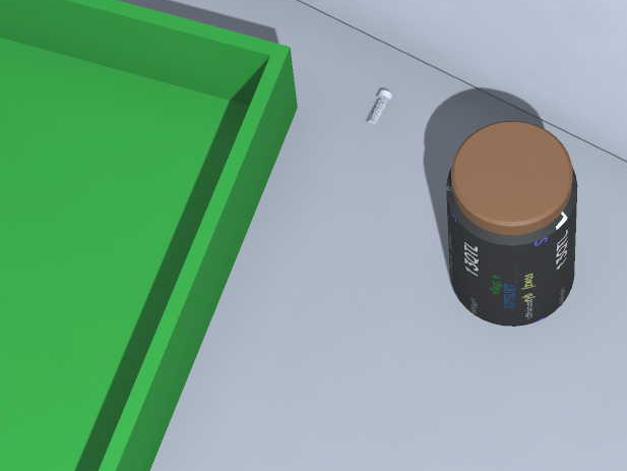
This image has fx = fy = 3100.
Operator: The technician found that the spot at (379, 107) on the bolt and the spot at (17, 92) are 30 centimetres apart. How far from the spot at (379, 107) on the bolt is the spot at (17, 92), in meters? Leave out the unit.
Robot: 0.3
